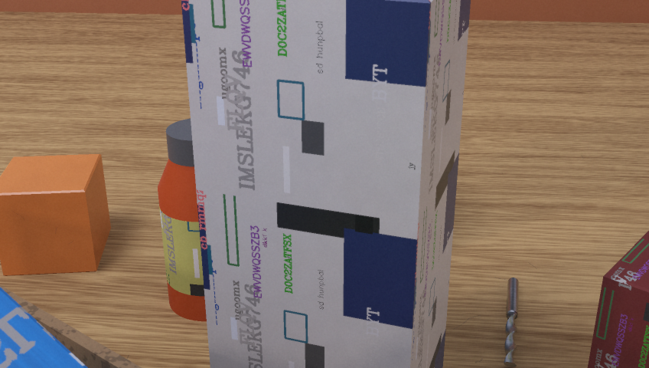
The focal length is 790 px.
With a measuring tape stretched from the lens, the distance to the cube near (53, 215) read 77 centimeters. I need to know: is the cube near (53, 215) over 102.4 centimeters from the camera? Nope.
